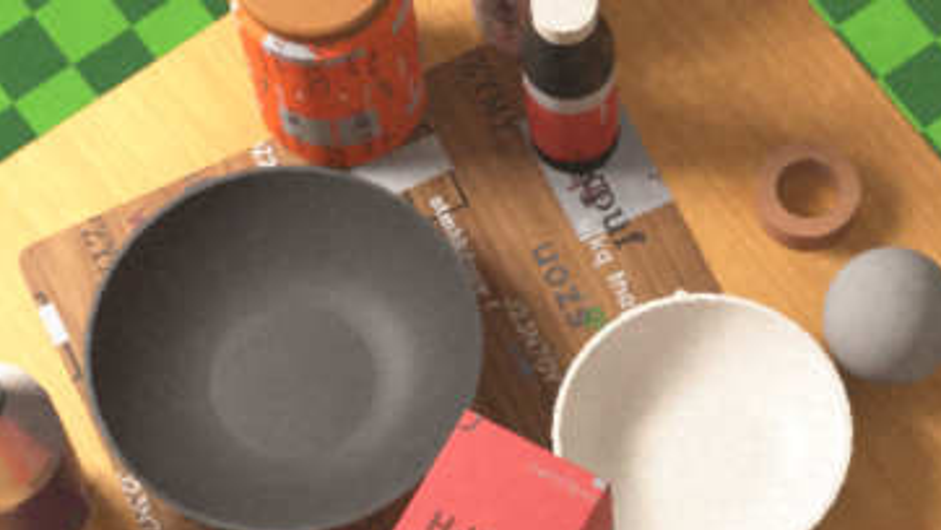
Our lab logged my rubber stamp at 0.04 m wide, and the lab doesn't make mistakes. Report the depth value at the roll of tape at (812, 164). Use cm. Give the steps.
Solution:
True size ~ 5.0 cm
Edges: (757, 196), (859, 196)
Size in the image = 859 - 757 = 102 px
Focal length ~ 3790 px
Distance = focal length * true size / size in the image = 3790 * 5.0 / 102 = 185.8 cm
